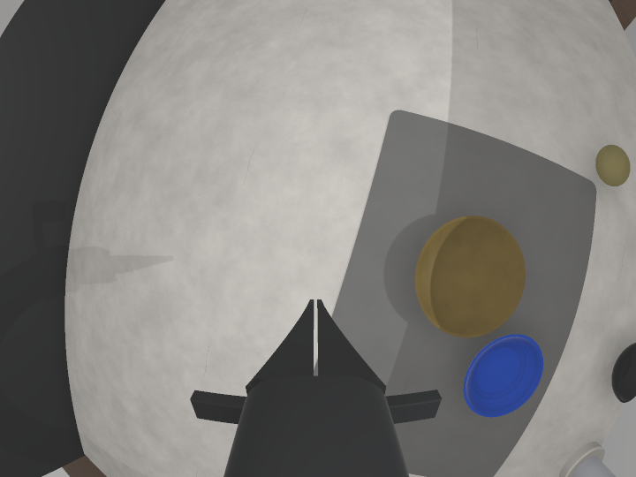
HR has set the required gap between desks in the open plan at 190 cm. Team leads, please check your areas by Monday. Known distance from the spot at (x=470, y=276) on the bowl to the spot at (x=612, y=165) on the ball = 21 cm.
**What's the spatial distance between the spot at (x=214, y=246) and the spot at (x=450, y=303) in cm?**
25.1 cm.

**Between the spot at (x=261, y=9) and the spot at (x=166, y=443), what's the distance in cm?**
68.6 cm.

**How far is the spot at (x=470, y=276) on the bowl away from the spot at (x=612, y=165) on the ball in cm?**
21 cm.

